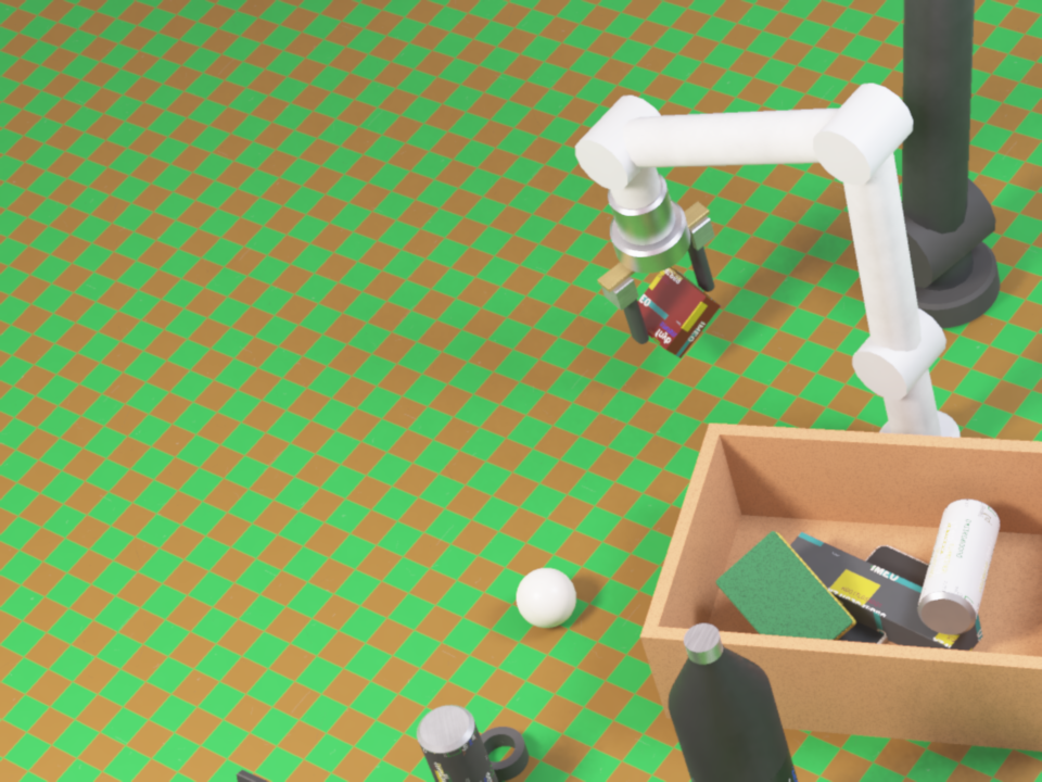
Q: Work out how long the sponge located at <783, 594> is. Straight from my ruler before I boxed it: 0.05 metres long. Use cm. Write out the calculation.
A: Actual size: about 5.0 cm, as given
No estimate is needed, so the answer is 5.0 cm.
